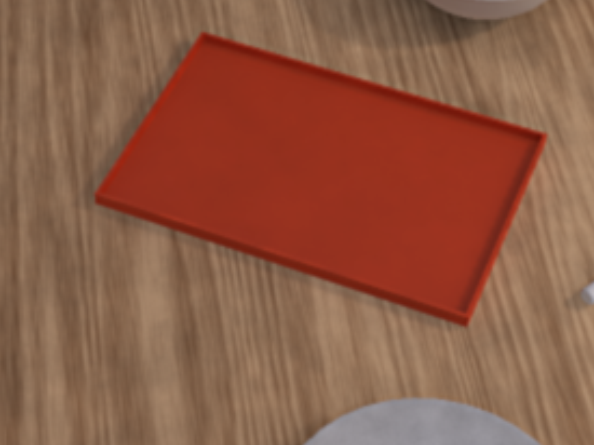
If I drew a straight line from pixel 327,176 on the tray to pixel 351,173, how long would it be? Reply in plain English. A string stretched from pixel 327,176 on the tray to pixel 351,173 would measure 1.9 centimeters.
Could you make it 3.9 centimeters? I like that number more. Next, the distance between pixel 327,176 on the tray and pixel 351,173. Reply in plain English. The distance from pixel 327,176 on the tray to pixel 351,173 is 1.9 centimeters.
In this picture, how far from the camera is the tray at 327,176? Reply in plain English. The depth of the tray at 327,176 is 135.7 centimeters.
